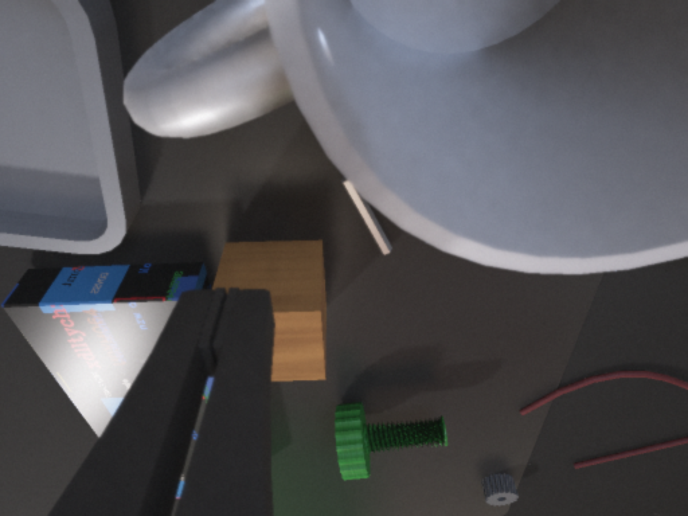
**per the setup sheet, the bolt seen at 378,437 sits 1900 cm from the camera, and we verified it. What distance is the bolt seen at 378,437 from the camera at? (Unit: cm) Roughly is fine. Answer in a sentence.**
That 1900 cm doesn't fit this picture. I'd estimate 24 cm.

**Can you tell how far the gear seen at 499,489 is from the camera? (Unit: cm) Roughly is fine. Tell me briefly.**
Somewhere near 31 cm.

